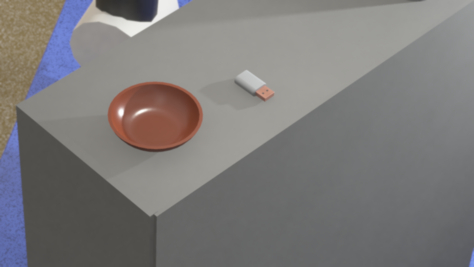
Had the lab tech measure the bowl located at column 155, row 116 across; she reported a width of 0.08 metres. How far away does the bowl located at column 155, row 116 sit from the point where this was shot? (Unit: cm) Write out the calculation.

True size = 8.0 cm (your figure)
Edge pixels: (107, 116), (202, 116)
Apparent size = 202 − 107 = 95 px
Focal length ≈ 1610 px
Distance from the camera = focal length × true size / apparent size = 1610 × 8.0 / 95 = 135.6 cm
